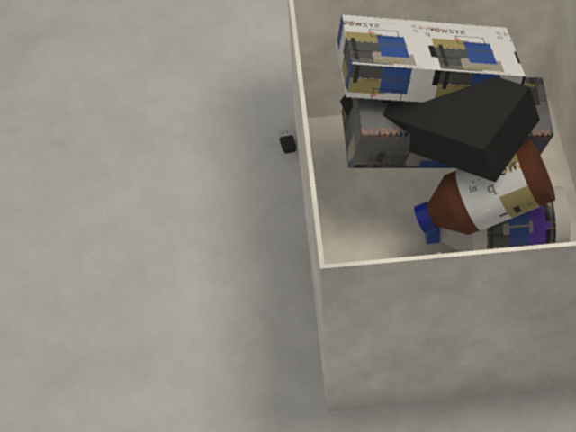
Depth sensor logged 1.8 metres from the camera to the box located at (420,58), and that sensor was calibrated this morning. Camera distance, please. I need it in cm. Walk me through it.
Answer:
Distance = 180.0 cm, as given
Answer: 180.0 cm
